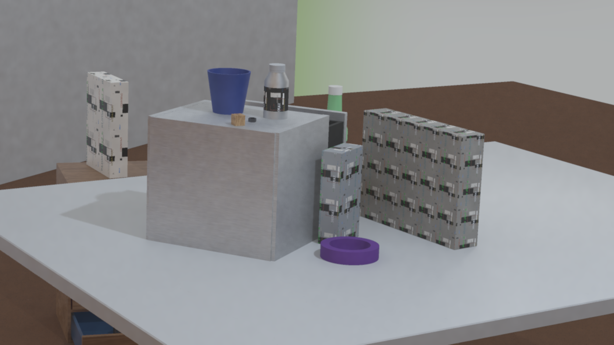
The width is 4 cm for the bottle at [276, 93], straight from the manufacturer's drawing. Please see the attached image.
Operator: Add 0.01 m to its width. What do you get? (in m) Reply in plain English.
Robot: It works out to 0.05 m.
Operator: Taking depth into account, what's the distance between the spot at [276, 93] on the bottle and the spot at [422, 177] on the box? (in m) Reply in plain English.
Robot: 0.3 m
